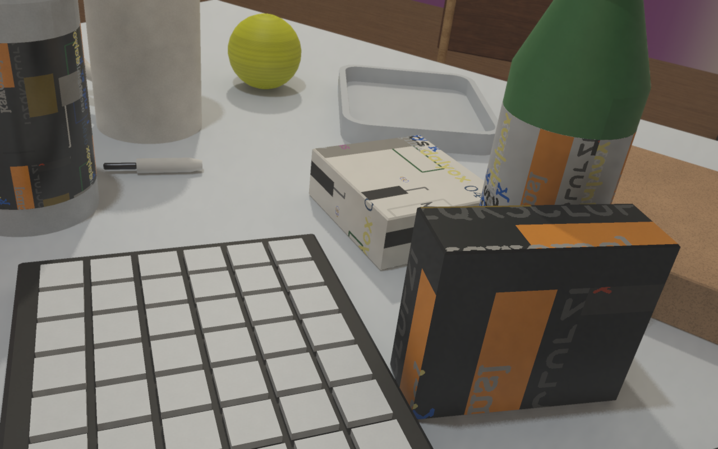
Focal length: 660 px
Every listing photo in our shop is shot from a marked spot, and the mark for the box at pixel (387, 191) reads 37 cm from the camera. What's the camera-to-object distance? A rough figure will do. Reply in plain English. It's 37 cm away.
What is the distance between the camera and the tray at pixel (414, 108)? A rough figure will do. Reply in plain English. The camera is 57 cm from the tray at pixel (414, 108).
